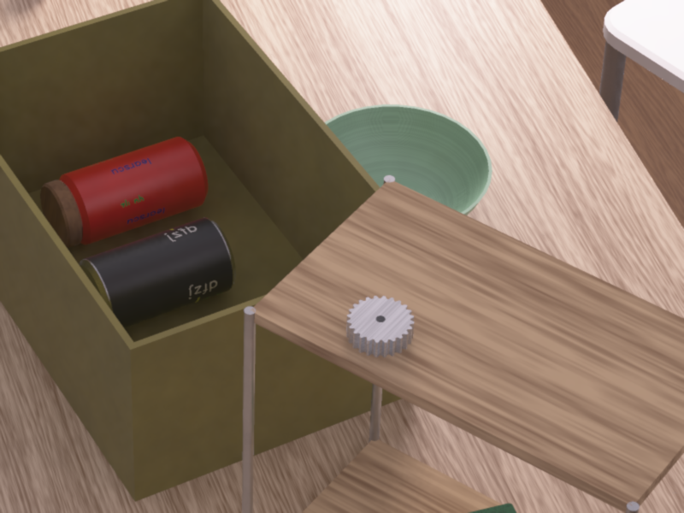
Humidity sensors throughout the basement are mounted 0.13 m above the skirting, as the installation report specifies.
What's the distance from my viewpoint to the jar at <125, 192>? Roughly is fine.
~2.3 m
